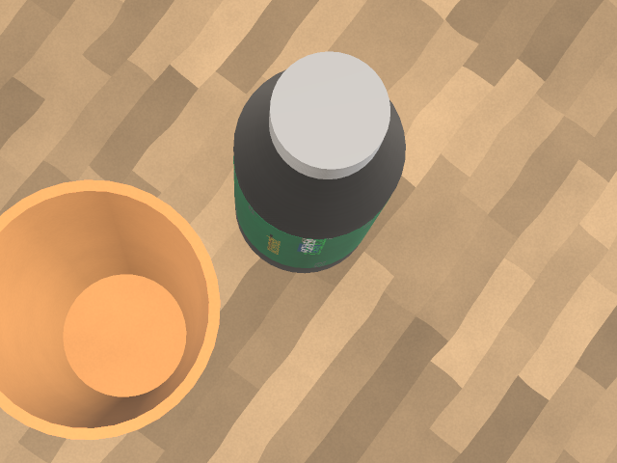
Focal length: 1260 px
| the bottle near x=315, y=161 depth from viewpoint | 0.31 meters |
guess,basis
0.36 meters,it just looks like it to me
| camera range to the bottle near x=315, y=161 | 0.31 meters |
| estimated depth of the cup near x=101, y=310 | 0.44 meters |
